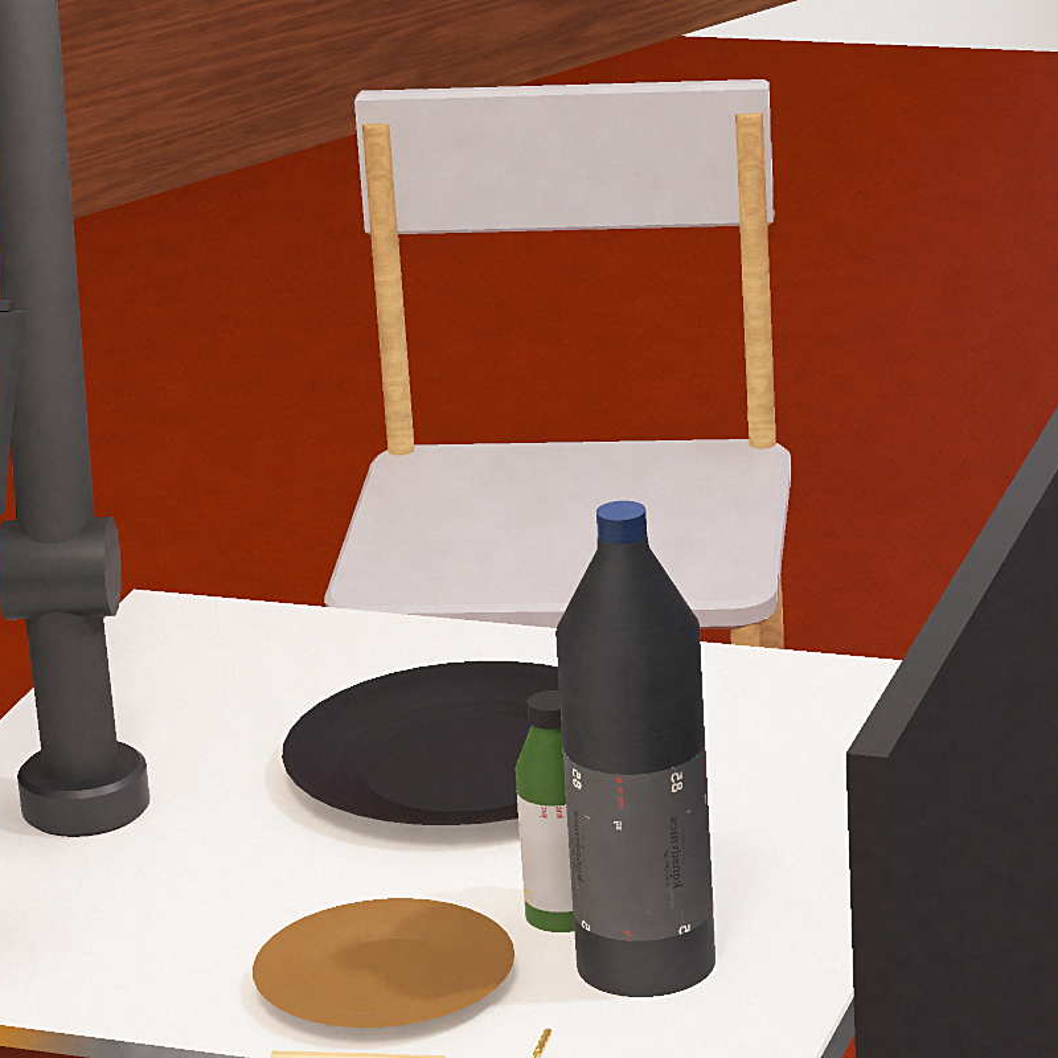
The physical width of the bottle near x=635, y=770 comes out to 0.09m.
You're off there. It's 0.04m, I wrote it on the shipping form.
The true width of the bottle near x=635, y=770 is 0.04m.
